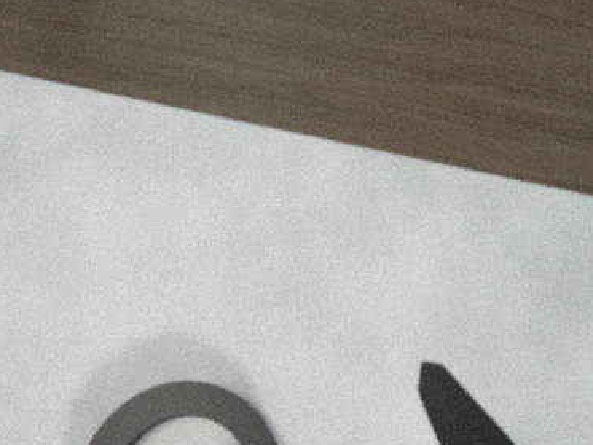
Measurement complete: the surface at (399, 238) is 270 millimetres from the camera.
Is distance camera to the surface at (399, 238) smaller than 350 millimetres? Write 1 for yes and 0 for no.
1
